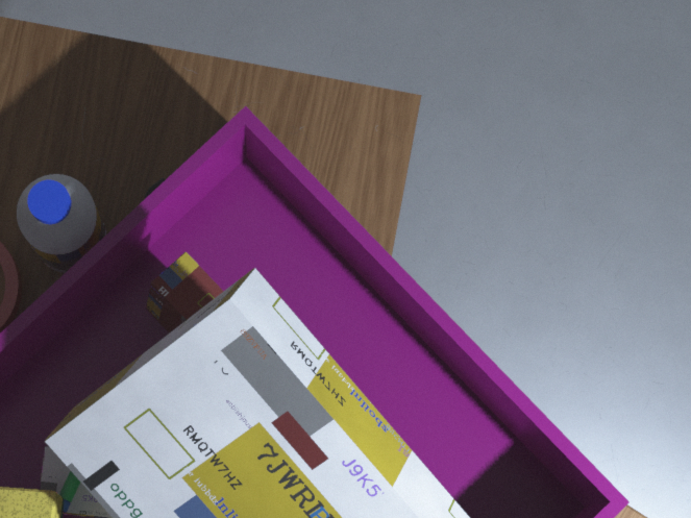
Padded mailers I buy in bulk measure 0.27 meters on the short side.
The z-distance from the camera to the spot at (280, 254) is 1.58 meters.
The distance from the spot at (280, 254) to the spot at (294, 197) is 0.05 meters.
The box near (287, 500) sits 1.37 meters from the camera.
